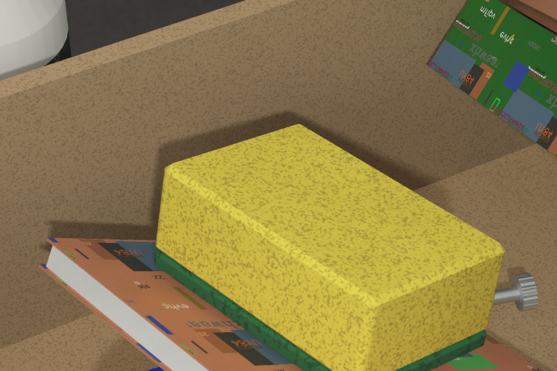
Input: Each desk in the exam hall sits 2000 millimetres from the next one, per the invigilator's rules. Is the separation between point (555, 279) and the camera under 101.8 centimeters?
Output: yes
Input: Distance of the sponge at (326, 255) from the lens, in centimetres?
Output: 56.1
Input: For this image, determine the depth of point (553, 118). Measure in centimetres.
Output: 64.1
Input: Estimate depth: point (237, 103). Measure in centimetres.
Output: 67.6
